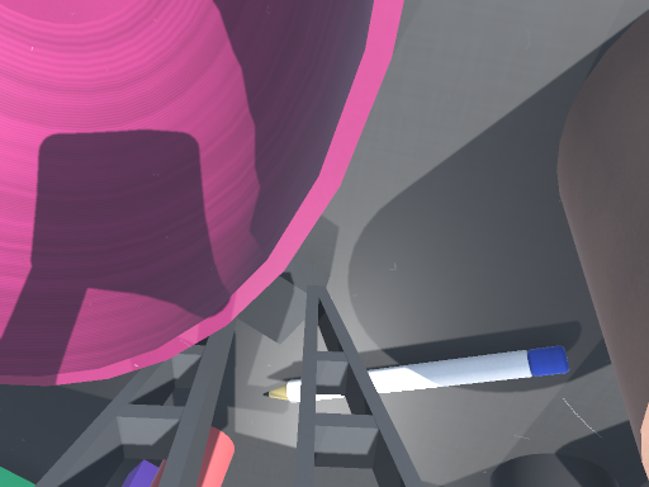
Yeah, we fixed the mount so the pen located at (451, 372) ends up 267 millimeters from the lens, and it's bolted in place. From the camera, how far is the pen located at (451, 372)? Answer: 267 millimeters.
